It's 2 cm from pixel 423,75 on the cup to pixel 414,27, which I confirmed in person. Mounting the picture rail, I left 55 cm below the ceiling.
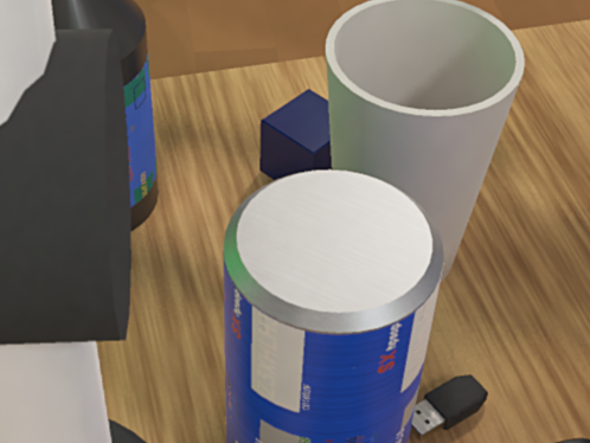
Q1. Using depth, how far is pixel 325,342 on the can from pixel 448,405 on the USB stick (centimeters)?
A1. It comes to 11 cm.

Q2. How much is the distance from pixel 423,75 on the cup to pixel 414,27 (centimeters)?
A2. Straight line: 2 cm.

